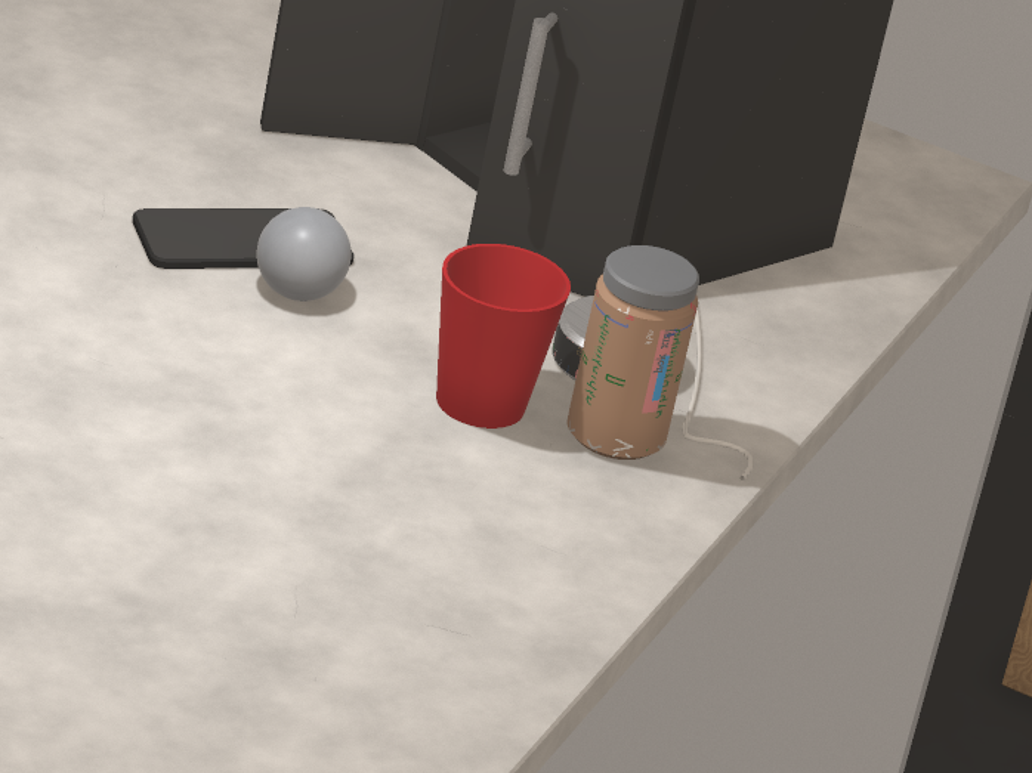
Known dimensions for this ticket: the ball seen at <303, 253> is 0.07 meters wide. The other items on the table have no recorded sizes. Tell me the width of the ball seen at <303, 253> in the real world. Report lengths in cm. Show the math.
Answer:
Physical size = 7.0 cm (given)
Answer: 7.0 cm
